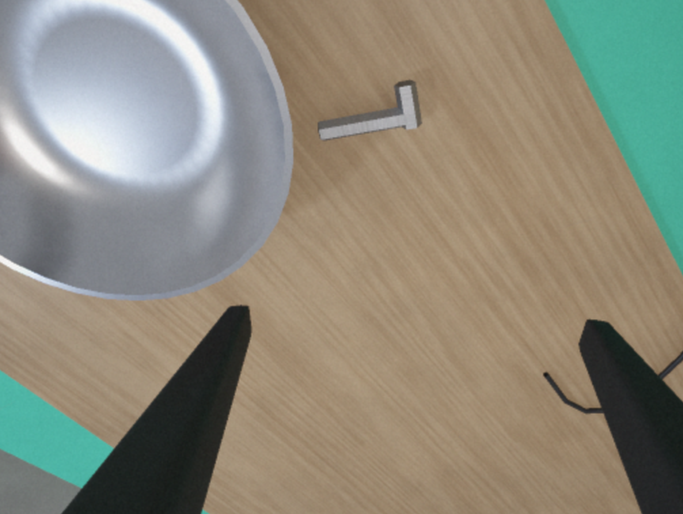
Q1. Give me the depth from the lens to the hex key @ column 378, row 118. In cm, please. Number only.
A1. 20.8

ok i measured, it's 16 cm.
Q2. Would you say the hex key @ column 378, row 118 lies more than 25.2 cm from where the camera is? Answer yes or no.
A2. no

